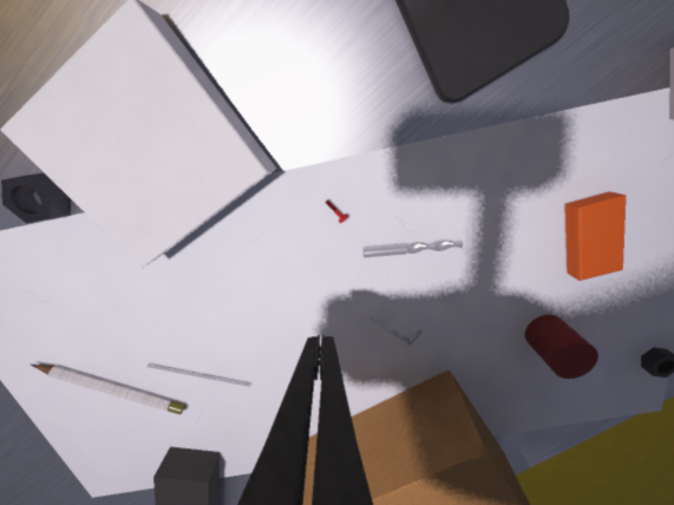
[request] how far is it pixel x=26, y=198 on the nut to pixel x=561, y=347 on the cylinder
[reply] roughly 342 millimetres
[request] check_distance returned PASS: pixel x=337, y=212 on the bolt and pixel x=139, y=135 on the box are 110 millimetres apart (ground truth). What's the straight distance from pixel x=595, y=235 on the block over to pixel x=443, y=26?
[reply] roughly 149 millimetres
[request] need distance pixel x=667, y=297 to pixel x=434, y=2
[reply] roughly 252 millimetres
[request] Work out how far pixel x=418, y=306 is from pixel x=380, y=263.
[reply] roughly 44 millimetres
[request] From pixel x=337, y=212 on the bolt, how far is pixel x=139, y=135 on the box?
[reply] 110 millimetres
